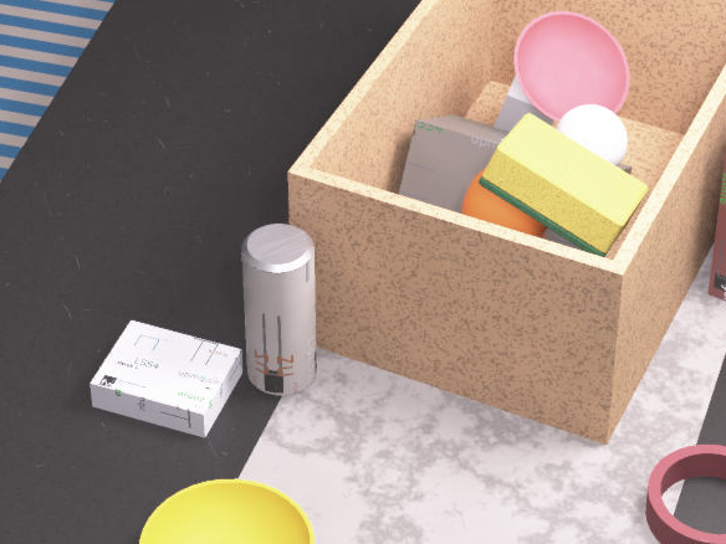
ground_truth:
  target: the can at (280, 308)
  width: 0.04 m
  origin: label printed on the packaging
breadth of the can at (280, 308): 0.04 m
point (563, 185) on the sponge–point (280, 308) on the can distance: 0.18 m
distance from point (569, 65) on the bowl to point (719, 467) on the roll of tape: 0.29 m
